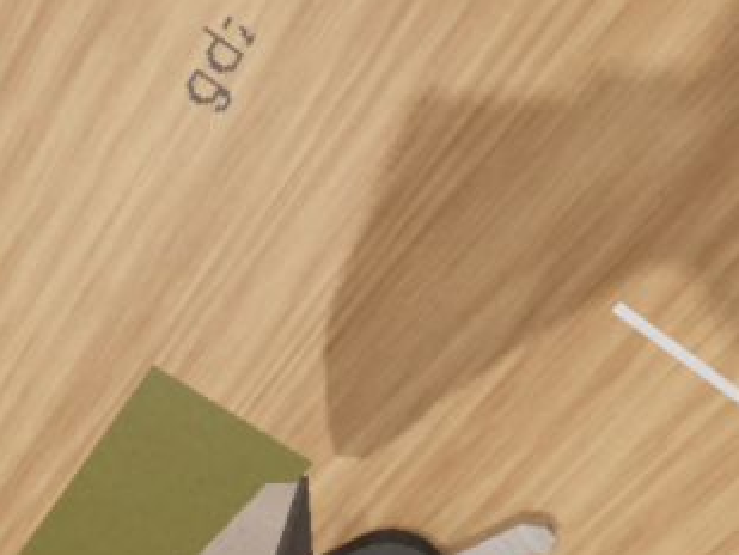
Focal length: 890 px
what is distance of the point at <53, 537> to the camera ~15.3 cm
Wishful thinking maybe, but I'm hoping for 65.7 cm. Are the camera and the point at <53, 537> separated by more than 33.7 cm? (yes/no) No
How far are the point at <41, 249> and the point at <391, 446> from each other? ~5.7 cm
